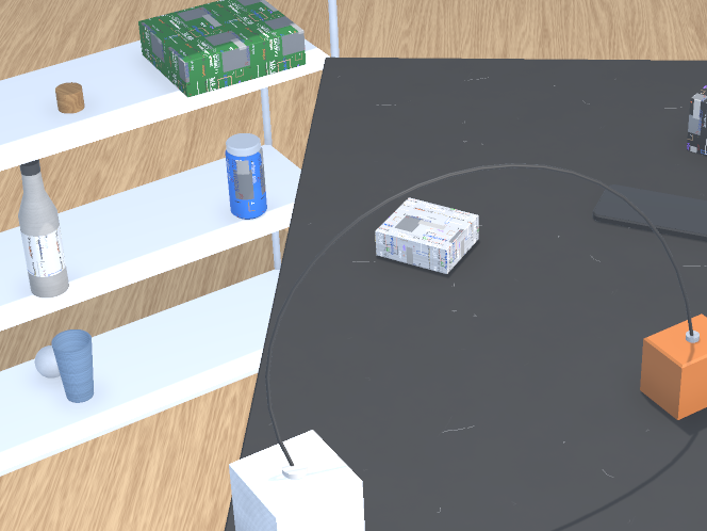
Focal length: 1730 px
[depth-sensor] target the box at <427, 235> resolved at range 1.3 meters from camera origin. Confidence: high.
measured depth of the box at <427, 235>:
1.3 meters.
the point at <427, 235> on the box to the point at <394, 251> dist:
0.03 meters.
